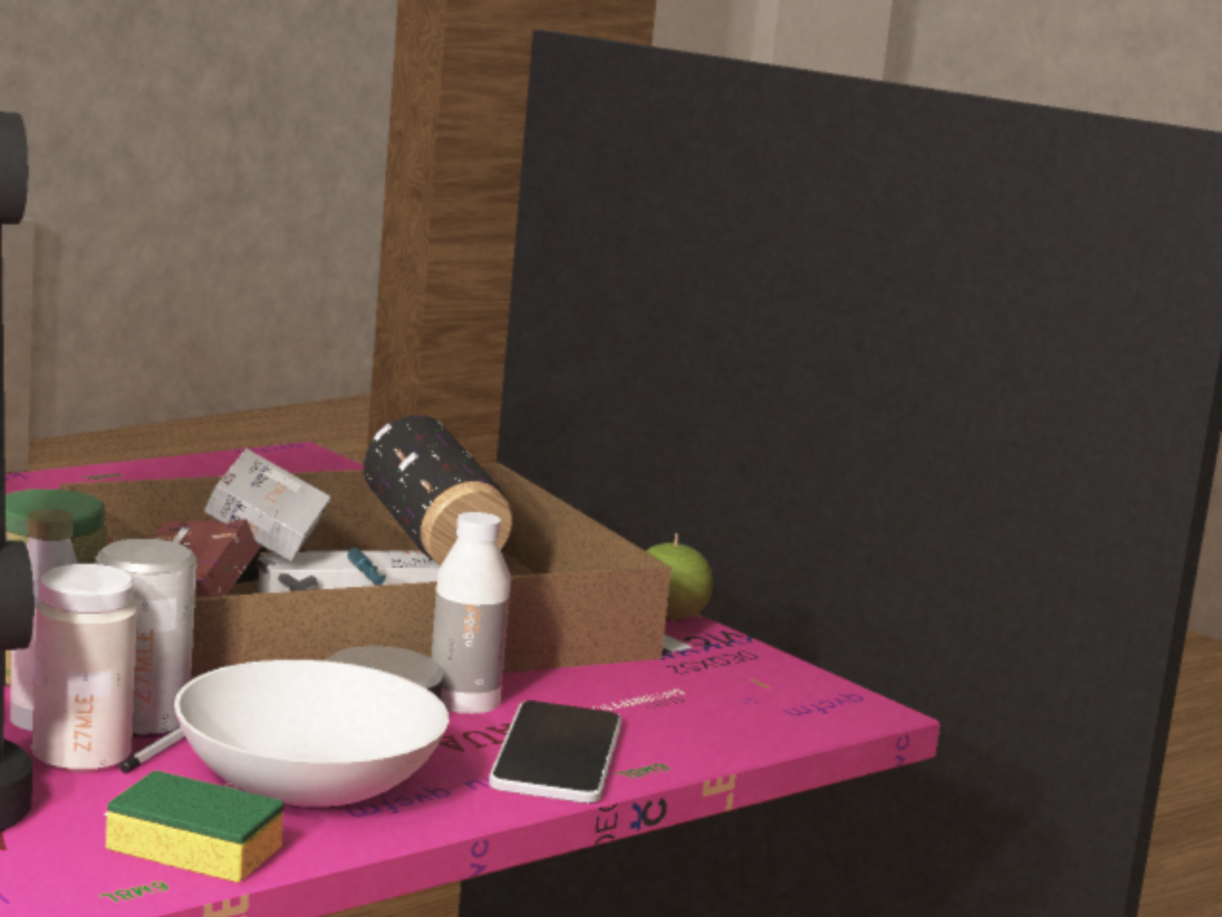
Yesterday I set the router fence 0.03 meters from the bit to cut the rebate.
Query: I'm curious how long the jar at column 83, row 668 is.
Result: 0.13 meters
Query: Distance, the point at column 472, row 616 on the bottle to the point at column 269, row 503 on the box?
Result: 0.24 meters
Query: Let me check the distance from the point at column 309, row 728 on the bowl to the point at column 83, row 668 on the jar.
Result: 0.17 meters
